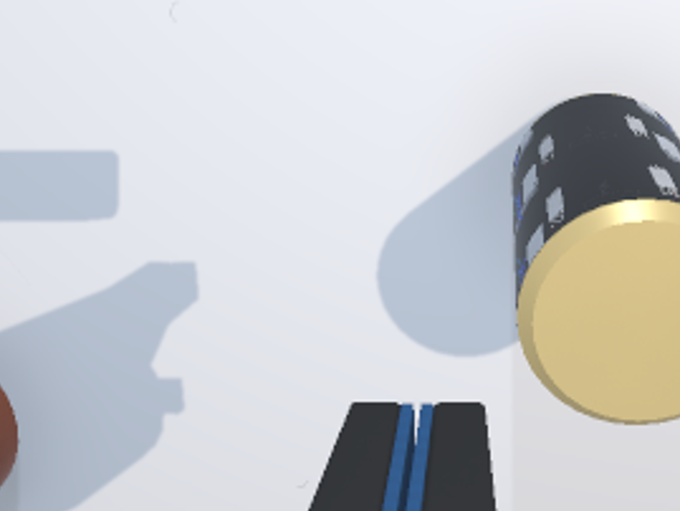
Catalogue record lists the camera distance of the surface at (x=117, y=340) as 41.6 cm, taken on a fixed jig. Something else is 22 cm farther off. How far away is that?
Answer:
63.6 cm
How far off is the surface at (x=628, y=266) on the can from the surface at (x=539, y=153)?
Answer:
approximately 8.1 cm
